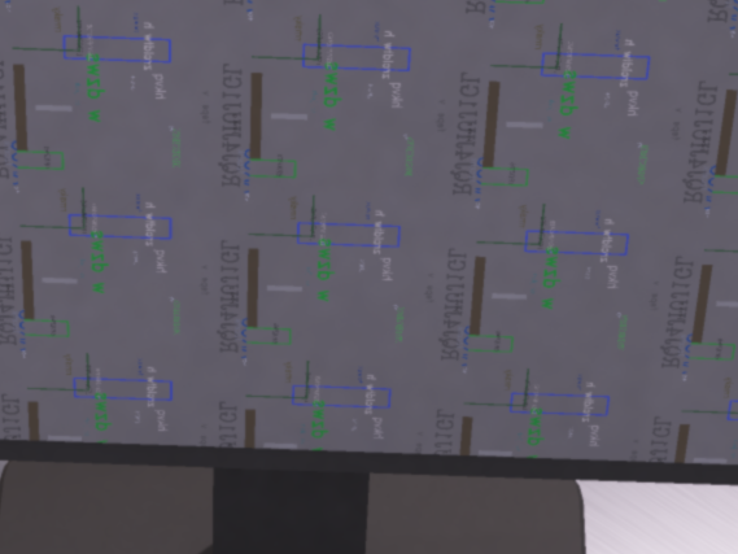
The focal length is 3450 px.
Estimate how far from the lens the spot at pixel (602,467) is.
about 119.6 centimetres
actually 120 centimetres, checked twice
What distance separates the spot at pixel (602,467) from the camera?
120 centimetres
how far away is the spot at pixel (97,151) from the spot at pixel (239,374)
about 10.8 centimetres
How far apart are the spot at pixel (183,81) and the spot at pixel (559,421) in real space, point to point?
about 19.4 centimetres
